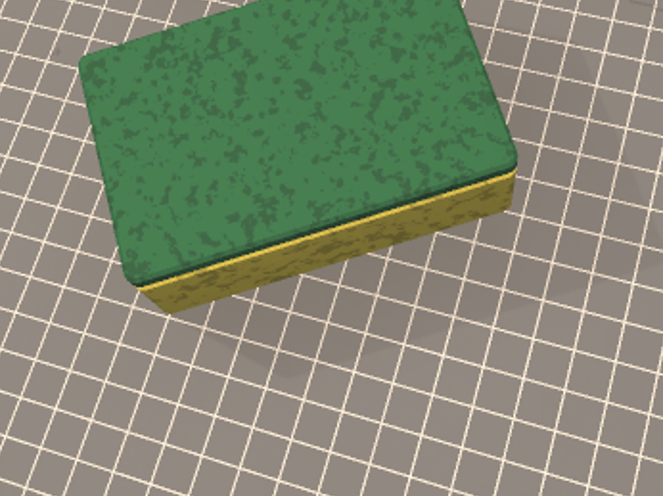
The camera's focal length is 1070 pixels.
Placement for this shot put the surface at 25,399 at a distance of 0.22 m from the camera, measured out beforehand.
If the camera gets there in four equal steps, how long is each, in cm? 5.5
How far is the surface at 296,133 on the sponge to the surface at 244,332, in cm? 4.4
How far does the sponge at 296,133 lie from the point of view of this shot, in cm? 19.9
